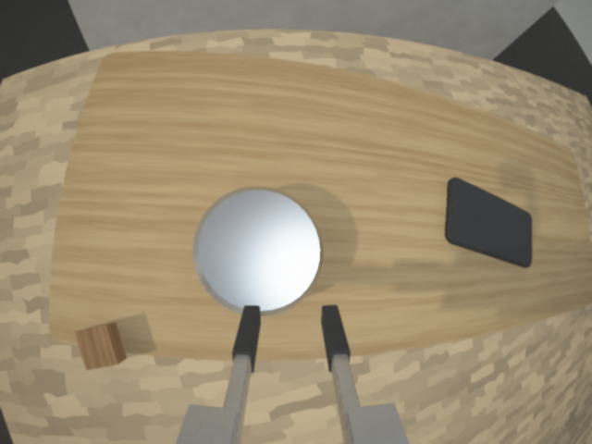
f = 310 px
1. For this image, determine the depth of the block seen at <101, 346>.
16.4 centimeters
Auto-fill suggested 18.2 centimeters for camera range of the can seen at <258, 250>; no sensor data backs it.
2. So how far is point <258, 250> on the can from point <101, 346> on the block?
12.8 centimeters
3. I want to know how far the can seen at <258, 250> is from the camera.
18.9 centimeters
